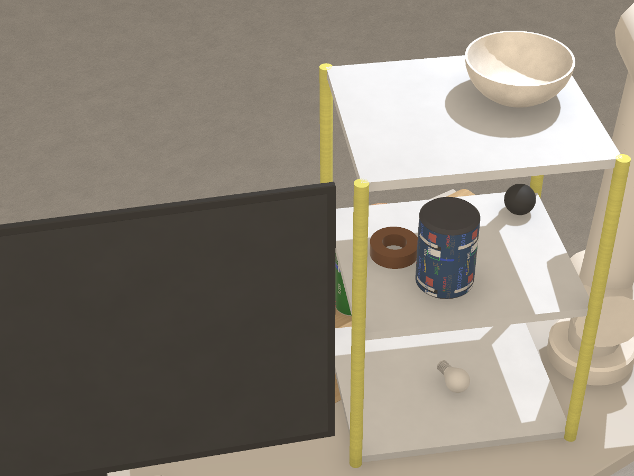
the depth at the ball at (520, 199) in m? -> Maybe 1.56 meters.
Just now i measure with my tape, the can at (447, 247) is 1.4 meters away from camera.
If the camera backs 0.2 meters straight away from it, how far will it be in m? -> That would be 1.6 meters.
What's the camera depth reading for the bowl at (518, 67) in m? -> It's 1.43 meters away.
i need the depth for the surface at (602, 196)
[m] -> The camera is 1.52 meters from the surface at (602, 196).
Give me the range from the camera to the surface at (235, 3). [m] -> The depth is 3.93 meters.
